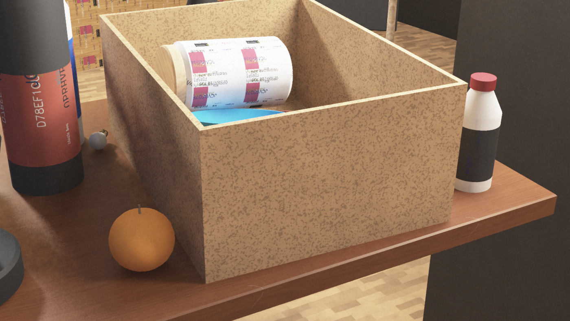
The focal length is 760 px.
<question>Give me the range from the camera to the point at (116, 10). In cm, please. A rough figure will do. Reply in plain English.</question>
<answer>I'd say 383 cm.</answer>
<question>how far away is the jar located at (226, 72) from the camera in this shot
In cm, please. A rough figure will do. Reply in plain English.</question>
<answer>Approximately 90 cm.</answer>
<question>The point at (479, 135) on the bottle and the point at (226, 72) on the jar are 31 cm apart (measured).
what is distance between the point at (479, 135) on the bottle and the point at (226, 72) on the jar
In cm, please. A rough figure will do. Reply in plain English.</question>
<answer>Straight line: 31 cm.</answer>
